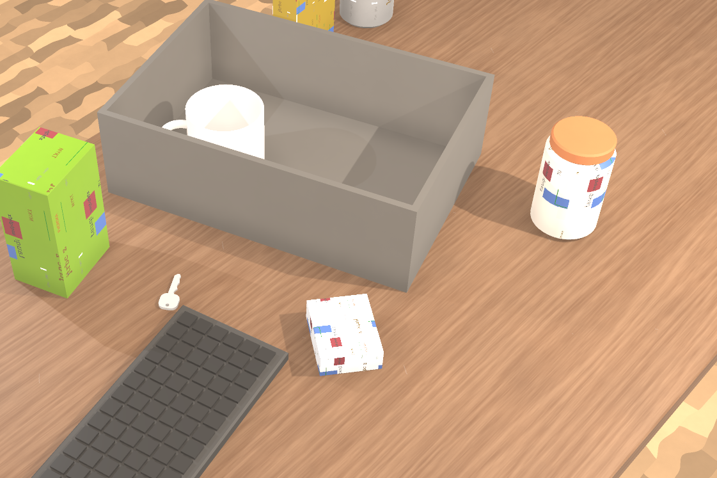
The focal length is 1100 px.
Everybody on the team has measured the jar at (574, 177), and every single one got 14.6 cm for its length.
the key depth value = 124.3 cm
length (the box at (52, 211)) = 19 cm
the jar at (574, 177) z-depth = 123.8 cm
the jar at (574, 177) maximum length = 14.6 cm
